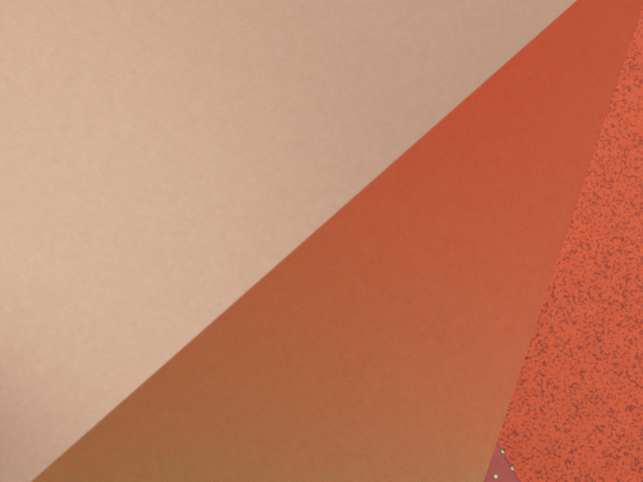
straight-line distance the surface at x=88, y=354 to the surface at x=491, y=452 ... 50.1 centimetres.
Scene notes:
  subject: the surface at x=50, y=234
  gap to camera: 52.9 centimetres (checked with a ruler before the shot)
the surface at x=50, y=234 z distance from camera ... 52.9 centimetres.
